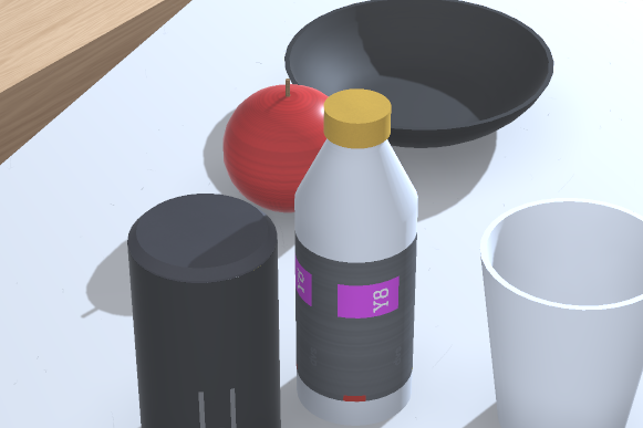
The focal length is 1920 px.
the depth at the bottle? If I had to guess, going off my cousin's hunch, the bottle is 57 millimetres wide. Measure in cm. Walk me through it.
Actual span ≈ 5.5 cm
Edges: (296, 257), (415, 257)
Apparent span = 415 − 296 = 119 px
Depth = focal length × actual span / apparent span = 1920 × 5.5 / 119 = 88.7 cm
